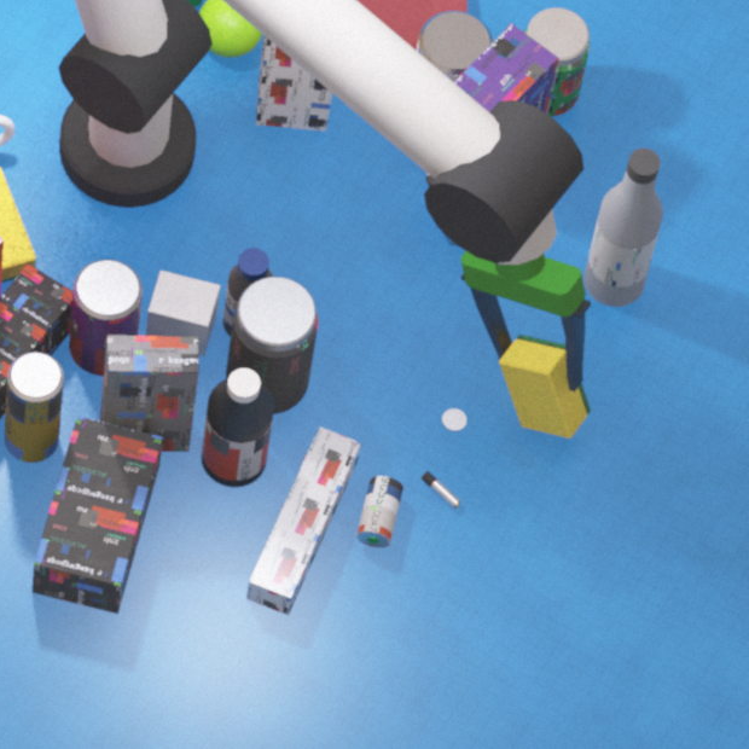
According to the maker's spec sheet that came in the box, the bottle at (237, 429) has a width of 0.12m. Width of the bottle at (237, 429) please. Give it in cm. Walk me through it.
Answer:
Actual size: about 12.0 cm (given)
No estimate is needed, so the answer is 12.0 cm.
